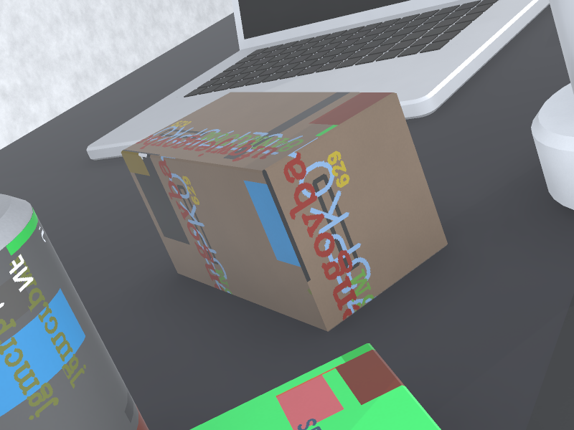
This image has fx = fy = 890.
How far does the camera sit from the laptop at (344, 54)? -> 71 centimeters.
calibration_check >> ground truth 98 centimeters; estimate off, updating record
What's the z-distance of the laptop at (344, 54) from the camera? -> 98 centimeters.
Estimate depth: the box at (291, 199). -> 46 centimeters.
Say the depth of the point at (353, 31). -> 108 centimeters.
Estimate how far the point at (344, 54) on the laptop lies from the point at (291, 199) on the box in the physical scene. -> 55 centimeters.
